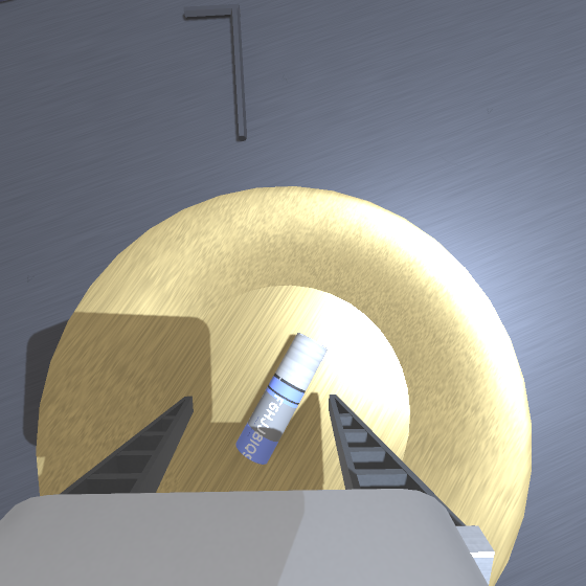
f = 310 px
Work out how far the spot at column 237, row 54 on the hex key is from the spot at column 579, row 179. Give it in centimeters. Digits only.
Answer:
18.2
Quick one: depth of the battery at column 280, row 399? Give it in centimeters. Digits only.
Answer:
11.8
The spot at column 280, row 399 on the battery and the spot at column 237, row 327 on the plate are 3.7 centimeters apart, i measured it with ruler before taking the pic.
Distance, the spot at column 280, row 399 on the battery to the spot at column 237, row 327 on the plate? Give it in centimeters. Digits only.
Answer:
3.7
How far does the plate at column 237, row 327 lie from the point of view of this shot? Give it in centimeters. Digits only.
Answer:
13.5
